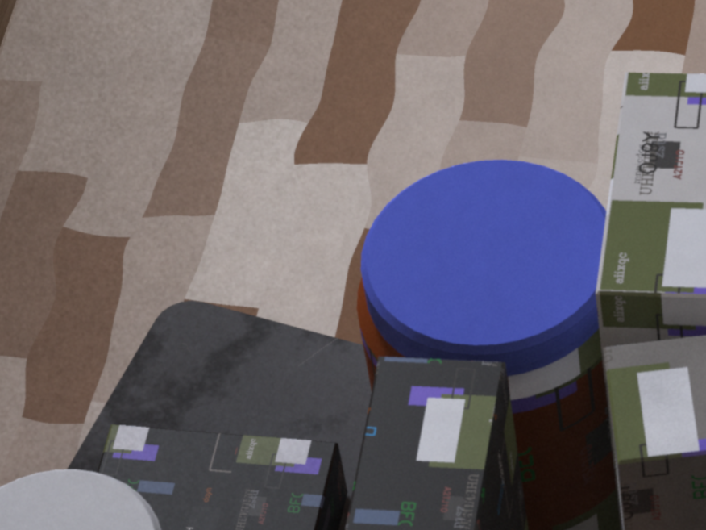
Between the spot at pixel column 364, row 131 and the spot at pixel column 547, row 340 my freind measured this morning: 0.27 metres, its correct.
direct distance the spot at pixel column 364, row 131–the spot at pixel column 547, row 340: 0.27 metres
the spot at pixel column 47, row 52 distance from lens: 1.42 metres
